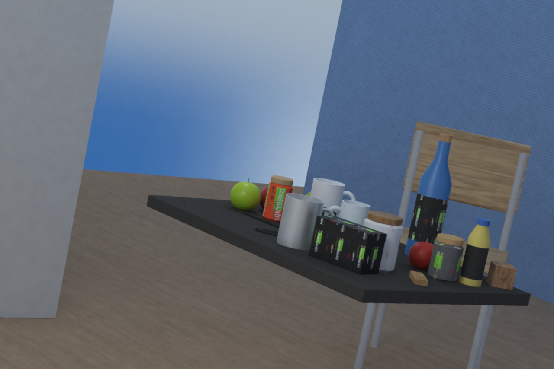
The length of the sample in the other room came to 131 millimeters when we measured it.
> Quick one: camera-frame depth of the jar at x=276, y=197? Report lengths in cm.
393 centimeters
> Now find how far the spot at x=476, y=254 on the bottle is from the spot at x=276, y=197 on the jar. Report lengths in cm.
56 centimeters
